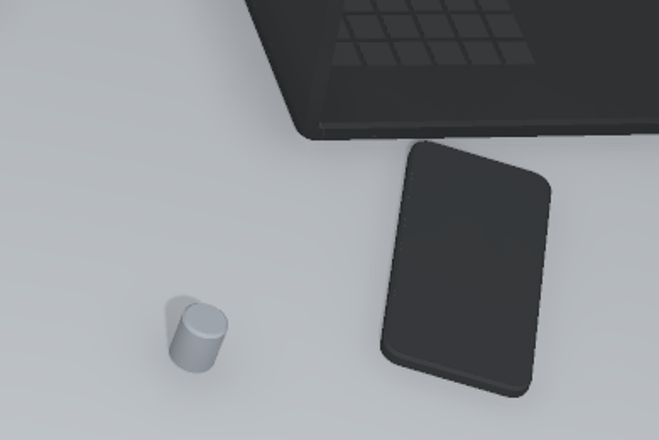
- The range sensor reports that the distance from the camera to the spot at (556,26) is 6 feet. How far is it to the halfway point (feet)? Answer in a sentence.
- It works out to 3 feet.
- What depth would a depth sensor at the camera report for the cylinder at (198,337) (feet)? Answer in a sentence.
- That's 5.2 feet.
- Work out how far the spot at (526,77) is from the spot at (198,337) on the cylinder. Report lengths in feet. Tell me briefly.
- 0.9 feet
